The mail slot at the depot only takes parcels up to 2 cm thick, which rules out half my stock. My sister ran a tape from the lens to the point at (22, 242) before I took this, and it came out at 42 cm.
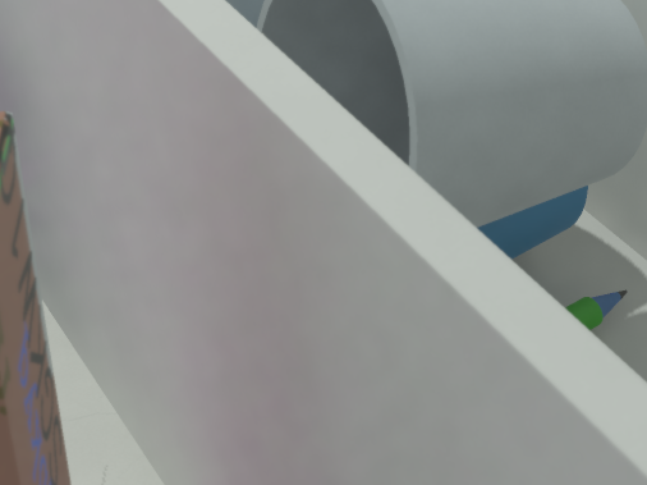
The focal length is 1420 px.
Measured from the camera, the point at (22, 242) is 42 cm away.
